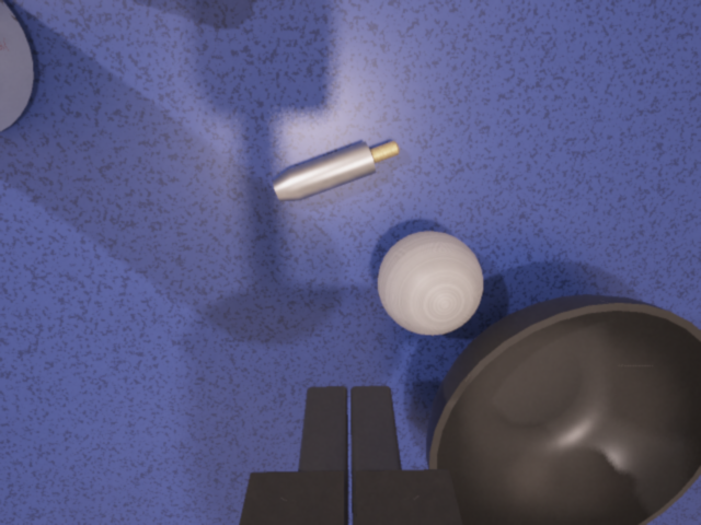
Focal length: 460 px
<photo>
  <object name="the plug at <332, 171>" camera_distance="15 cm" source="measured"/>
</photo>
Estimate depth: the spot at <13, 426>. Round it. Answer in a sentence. Seen from the camera, the spot at <13, 426> lies at a depth of 18 cm.
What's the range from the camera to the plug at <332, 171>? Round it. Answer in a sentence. The camera sees the plug at <332, 171> at a depth of 15 cm.
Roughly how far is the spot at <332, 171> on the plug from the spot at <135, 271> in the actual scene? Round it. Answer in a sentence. The Euclidean distance from the spot at <332, 171> on the plug to the spot at <135, 271> measures 8 cm.
